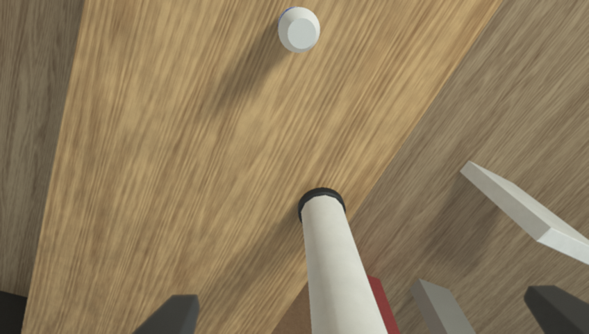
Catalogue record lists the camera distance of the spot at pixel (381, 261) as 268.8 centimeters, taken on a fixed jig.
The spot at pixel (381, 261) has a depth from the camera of 268.8 centimeters.
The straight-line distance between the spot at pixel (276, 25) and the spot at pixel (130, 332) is 102.2 centimeters.
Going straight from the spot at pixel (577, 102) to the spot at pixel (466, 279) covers 164.7 centimeters.
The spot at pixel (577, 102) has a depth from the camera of 212.5 centimeters.
